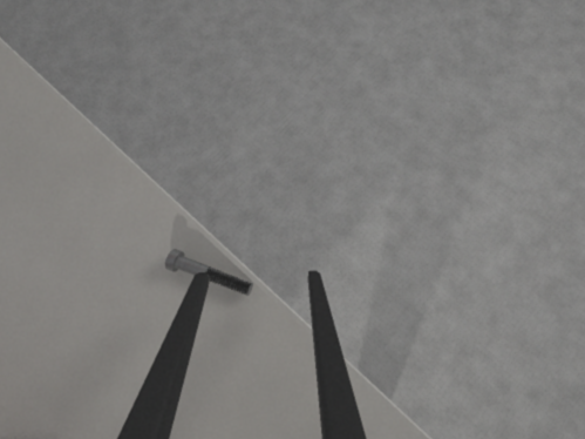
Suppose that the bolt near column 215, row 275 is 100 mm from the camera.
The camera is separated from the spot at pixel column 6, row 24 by 966 mm.
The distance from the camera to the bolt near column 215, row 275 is 100 mm.
